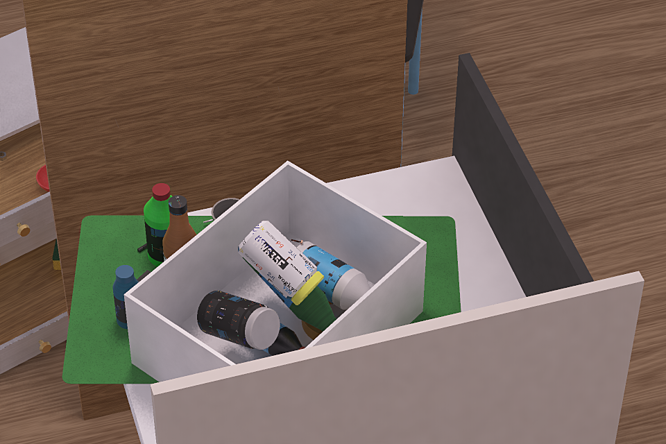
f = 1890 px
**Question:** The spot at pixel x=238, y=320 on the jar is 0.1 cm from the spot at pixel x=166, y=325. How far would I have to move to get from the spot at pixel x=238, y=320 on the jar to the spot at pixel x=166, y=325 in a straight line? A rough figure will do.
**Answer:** Roughly 0.1 meters. The 0.1 cm figure must have the wrong number or unit.

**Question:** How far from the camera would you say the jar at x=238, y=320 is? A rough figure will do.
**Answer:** Around 3 meters.

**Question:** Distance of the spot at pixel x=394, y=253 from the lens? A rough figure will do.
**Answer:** Roughly 3.2 meters.

